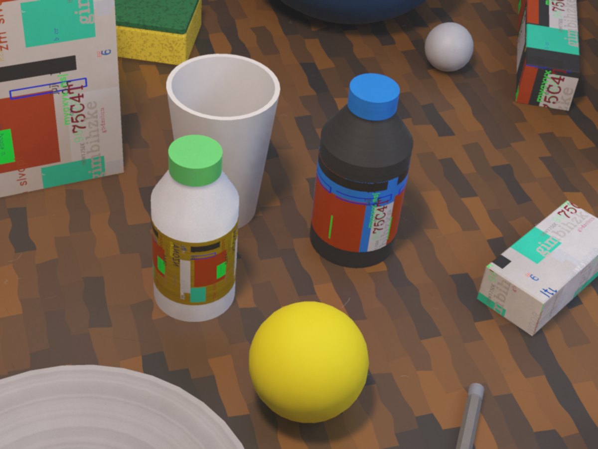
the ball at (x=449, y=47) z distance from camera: 821 mm.
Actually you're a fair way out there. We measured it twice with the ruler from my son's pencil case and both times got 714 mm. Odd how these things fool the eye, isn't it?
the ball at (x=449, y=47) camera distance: 714 mm.
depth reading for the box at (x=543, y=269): 556 mm.
